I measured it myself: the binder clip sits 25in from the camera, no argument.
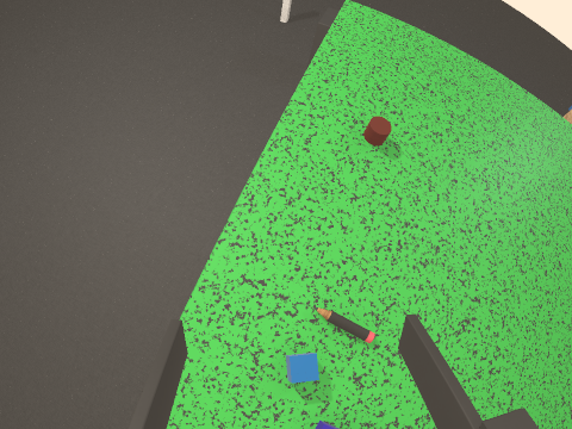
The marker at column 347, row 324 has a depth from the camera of 17in.
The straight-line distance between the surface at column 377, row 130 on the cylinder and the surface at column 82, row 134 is 62in.
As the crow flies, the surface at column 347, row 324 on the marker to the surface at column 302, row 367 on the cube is 3in.
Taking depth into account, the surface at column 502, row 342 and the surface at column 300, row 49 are 76in apart.
